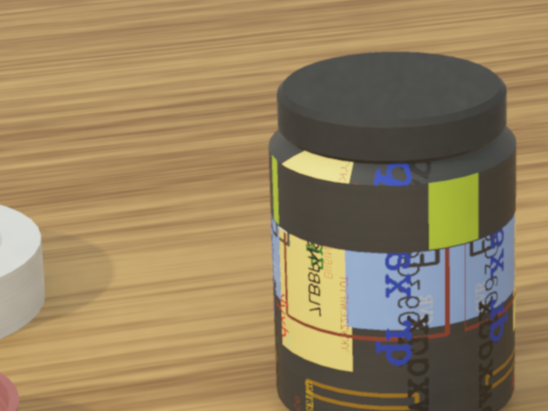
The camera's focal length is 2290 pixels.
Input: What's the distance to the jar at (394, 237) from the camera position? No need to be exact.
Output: 72 cm
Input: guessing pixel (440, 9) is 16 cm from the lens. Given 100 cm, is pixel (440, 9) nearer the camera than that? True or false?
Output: False
